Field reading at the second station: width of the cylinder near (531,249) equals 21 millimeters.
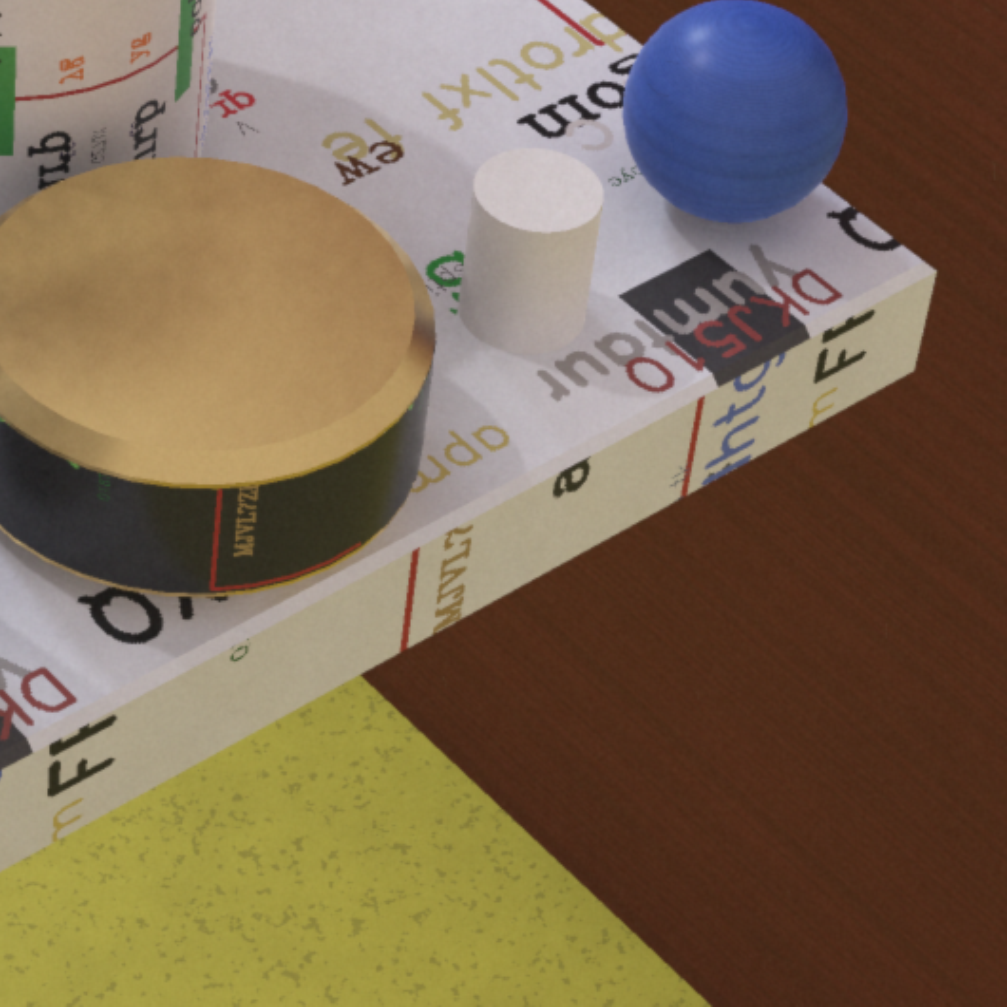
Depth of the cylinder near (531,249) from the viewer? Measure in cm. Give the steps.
Real size = 2.1 cm (as stated)
Endpoints: (467, 242), (593, 260)
Size in pixels = sqrt((593 - 467)^2 + (260 - 242)^2) = 127 px
Focal length ≈ 4170 px
Distance from the camera = focal length * real size / size in pixels = 4170 * 2.1 / 127 = 69.0 cm
